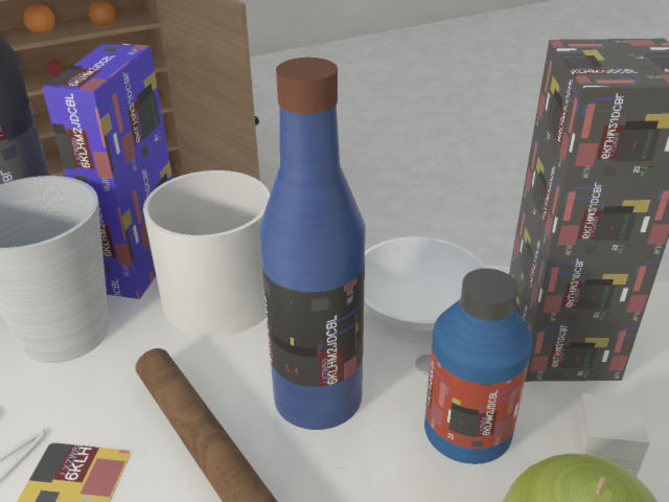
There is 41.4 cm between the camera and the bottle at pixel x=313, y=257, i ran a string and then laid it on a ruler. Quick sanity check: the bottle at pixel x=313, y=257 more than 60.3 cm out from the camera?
Nope

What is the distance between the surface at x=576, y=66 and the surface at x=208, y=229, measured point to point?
34.6 cm

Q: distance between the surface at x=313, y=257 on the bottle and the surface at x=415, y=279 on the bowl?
23.6 cm

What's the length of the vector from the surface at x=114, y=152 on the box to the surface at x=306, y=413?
24.8 cm

